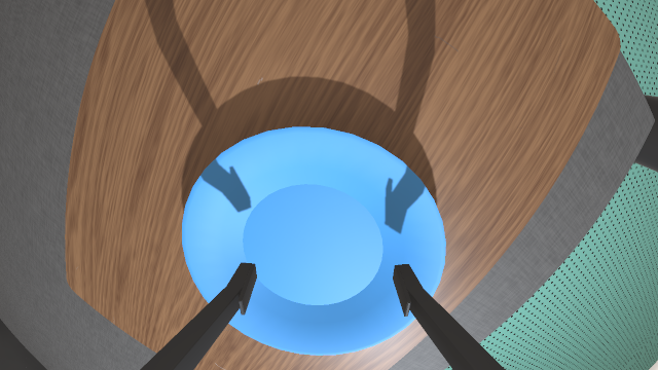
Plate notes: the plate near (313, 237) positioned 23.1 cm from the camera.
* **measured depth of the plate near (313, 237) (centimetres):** 23.1
